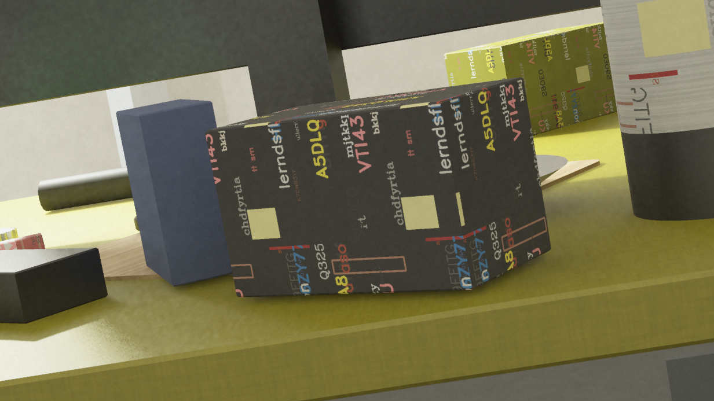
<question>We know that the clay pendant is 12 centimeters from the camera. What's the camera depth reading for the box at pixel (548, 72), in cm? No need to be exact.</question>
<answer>111 centimeters</answer>
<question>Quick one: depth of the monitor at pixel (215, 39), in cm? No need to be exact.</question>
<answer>97 centimeters</answer>
